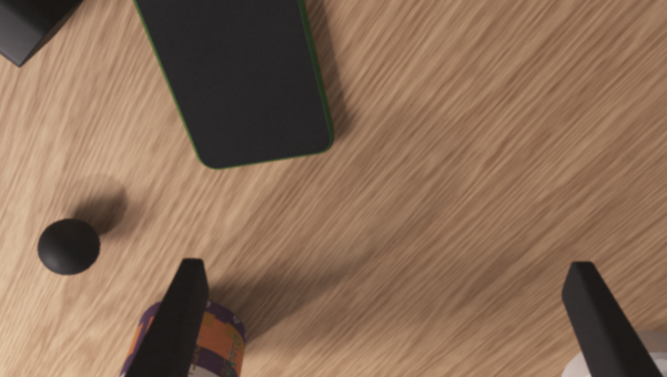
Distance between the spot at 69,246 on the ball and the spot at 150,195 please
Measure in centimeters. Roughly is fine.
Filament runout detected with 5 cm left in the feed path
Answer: 5 cm
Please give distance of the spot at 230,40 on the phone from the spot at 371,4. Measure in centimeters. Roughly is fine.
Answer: 6 cm
